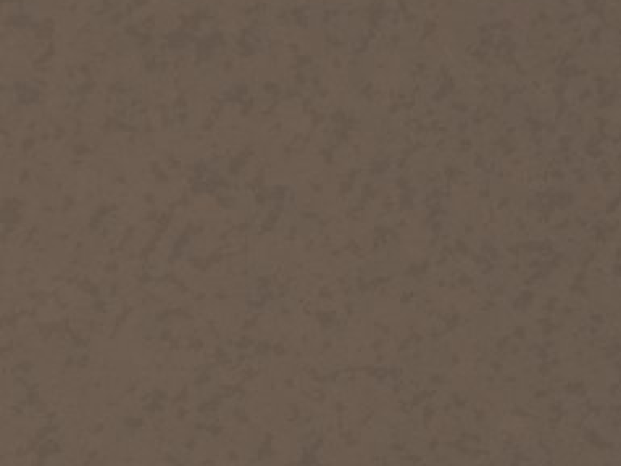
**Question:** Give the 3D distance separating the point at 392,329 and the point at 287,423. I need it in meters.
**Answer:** 0.016 metres.

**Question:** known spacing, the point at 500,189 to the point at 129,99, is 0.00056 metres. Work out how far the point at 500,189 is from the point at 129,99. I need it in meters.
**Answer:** I think there's been a mix-up: it looks like 0.043 metres, not 0.00056 metres.

